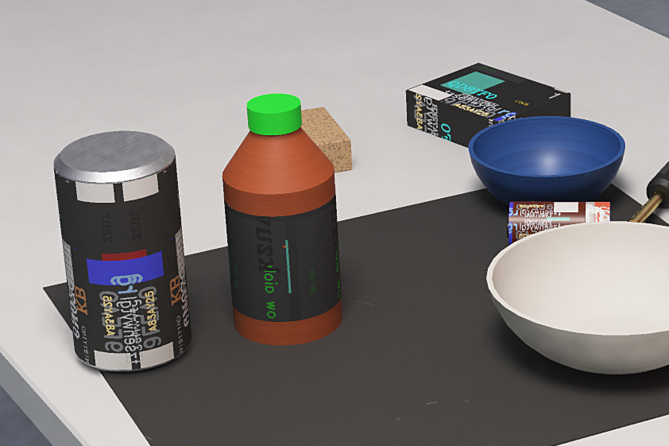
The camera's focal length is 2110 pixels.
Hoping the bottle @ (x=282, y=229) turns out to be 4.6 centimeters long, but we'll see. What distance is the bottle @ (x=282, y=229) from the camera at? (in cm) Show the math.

Real span: about 14.2 cm
Endpoints: (273, 94), (289, 344)
Span in pixels = sqrt((289 - 273)^2 + (344 - 94)^2) = 251 px
Distance = focal length * real span / span in pixels = 2110 * 14.2 / 251 = 119.4 cm
